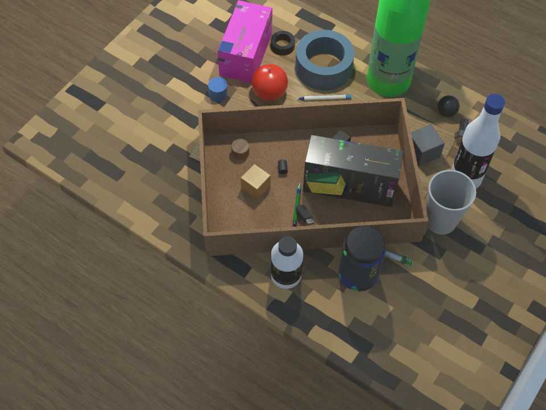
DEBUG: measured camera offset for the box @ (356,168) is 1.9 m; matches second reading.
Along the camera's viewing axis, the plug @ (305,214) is 2 m out.
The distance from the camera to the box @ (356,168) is 1.9 m.
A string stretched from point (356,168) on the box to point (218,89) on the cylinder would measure 0.5 m.
